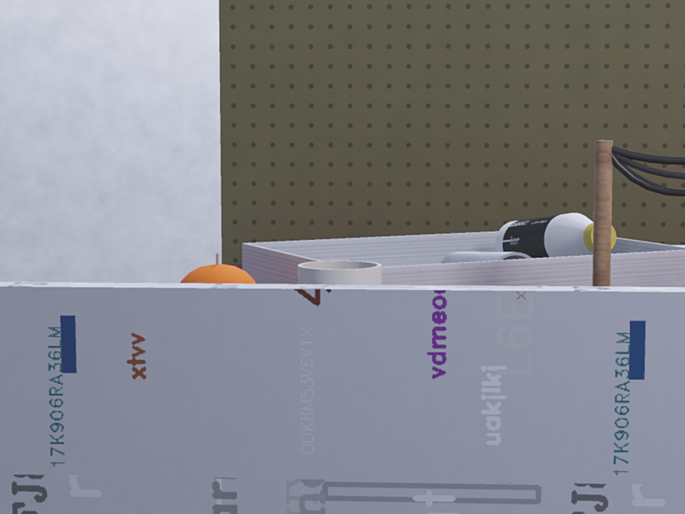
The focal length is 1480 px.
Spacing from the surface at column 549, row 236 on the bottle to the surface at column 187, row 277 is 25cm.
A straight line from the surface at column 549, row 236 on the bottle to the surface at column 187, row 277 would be 25cm long.
